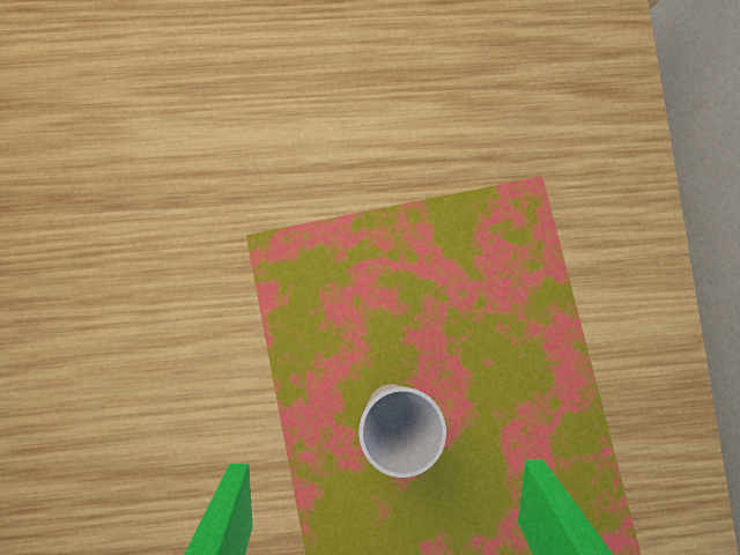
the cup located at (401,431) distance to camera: 44.4 centimeters
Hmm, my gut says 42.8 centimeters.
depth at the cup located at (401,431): 44.4 centimeters
